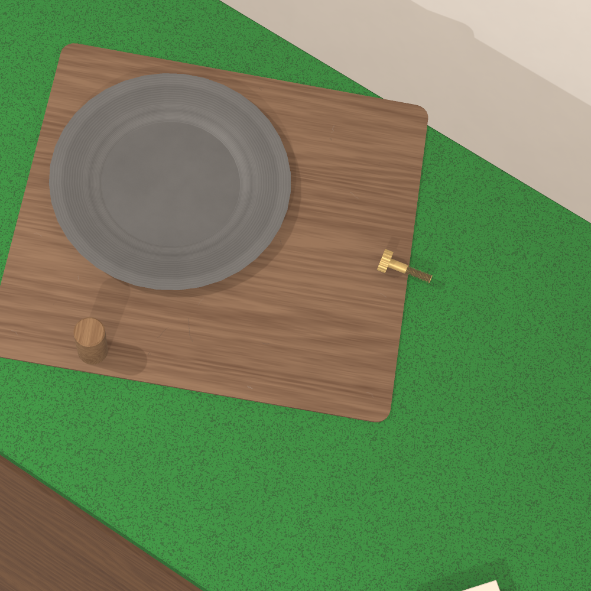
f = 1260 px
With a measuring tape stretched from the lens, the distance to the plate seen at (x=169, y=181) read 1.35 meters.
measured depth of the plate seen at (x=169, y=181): 1.35 meters
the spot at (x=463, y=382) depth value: 1.31 meters
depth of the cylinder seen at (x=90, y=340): 1.22 meters
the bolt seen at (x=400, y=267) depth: 1.32 meters
